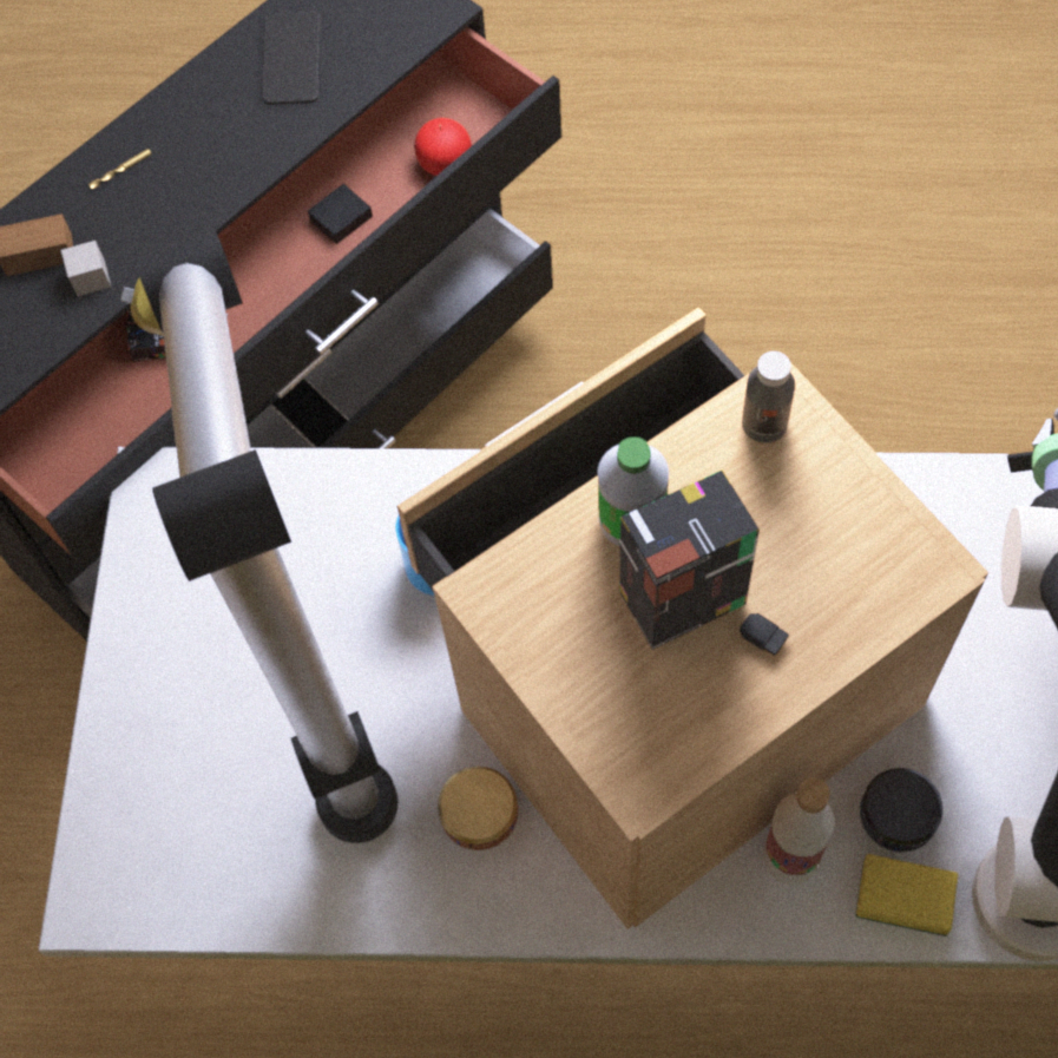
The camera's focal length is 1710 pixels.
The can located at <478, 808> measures 0.09 m across.
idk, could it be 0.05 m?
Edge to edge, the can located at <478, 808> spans 0.09 m.
